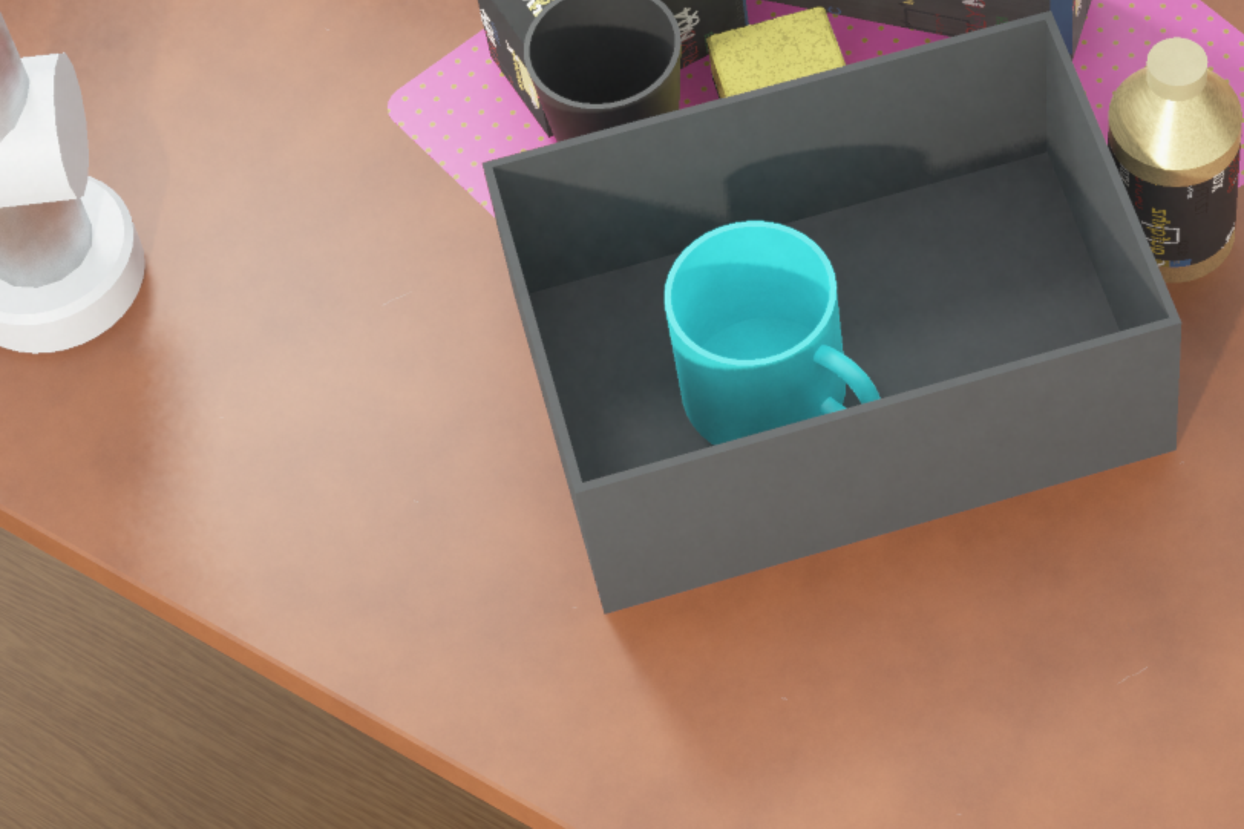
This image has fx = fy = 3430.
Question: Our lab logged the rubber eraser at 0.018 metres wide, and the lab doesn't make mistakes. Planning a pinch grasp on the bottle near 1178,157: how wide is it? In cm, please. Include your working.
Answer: Depth ≈ 173.3 cm
Opposite edges: (1123, 183), (1240, 134)
Apparent size = √((1240 − 1123)² + (183 − 134)²) = 127 px
Real size = depth × apparent size / focal length = 173.3 × 127 / 3430 = 6.4 cm
